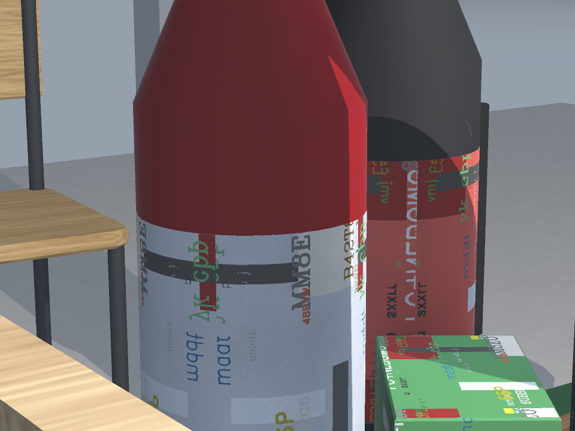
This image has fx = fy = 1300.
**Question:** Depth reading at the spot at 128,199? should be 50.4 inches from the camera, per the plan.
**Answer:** The camera is 179.6 inches from the spot at 128,199.

